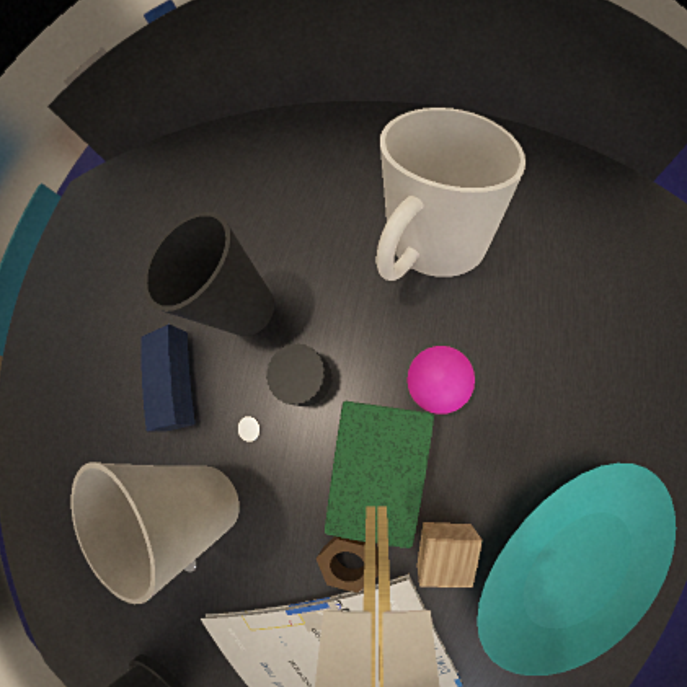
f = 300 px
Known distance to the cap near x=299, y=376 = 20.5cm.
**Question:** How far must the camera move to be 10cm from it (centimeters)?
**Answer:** It works out to 10.5cm.

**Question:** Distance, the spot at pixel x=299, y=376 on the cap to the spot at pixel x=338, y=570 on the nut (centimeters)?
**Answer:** 14.7cm

